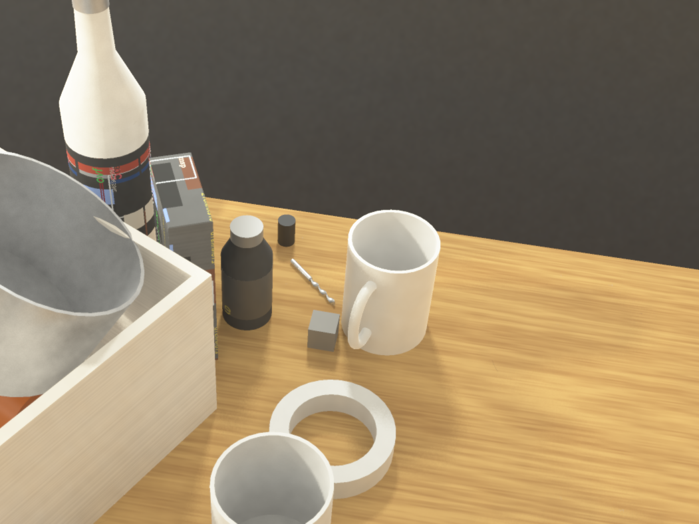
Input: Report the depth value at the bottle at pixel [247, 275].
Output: 95.6 cm
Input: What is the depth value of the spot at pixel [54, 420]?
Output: 73.4 cm
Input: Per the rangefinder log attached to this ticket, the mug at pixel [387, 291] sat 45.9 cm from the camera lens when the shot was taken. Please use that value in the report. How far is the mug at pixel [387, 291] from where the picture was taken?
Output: 45.9 cm
